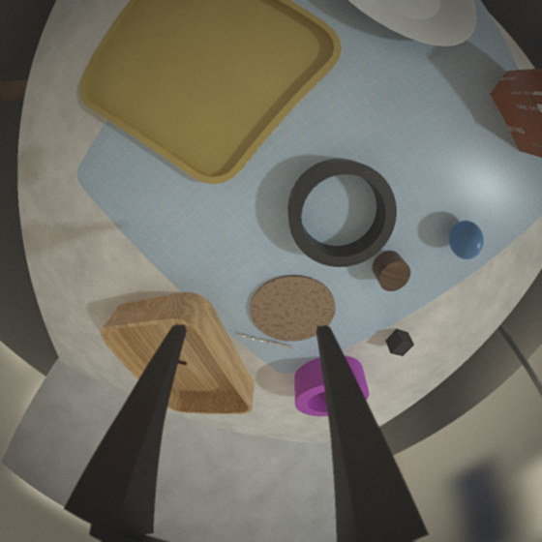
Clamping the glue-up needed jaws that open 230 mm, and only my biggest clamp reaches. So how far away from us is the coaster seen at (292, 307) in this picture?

274 mm

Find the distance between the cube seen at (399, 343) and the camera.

278 mm

